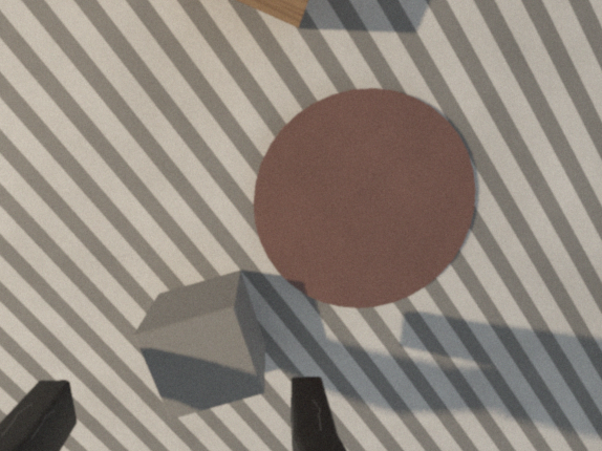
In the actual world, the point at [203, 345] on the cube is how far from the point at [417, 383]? 116 millimeters
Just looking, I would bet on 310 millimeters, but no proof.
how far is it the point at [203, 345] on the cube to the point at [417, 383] 116 millimeters
